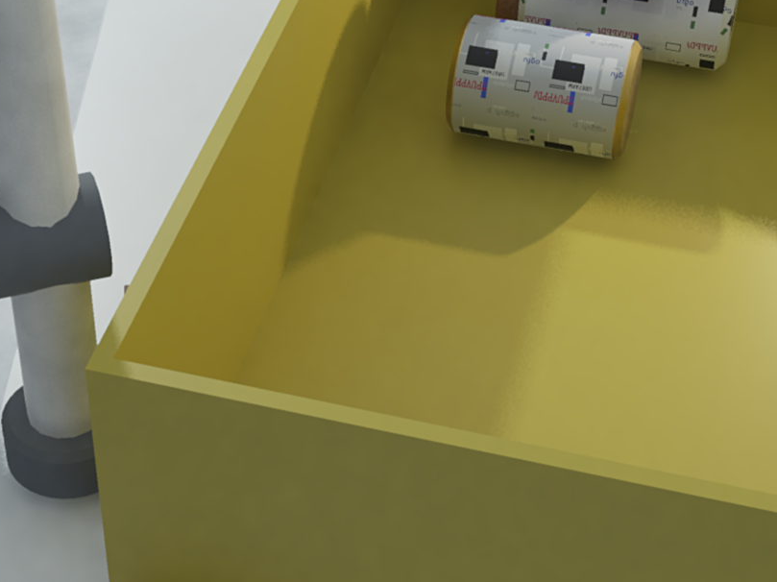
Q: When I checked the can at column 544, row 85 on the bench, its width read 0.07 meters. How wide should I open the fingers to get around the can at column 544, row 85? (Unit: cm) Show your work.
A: Real size = 7.0 cm (your figure)
There's nothing to calculate: the width is 7.0 cm.
